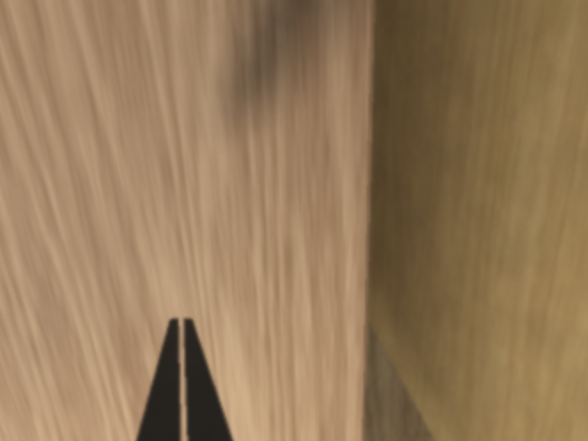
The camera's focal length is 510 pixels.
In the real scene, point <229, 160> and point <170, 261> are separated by 44 millimetres, point to point.
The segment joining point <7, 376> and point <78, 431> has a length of 41 millimetres.
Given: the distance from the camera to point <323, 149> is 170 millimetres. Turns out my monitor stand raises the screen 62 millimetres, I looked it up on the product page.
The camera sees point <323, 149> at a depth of 170 millimetres.
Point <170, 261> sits 177 millimetres from the camera.
